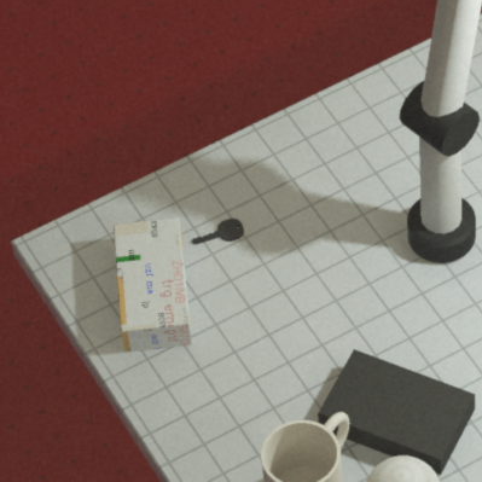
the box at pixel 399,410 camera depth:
9 feet
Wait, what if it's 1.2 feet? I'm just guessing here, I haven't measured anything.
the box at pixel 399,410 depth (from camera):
9 feet
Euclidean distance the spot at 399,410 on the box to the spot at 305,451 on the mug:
0.3 feet
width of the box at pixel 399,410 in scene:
0.3 feet
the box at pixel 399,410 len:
0.4 feet
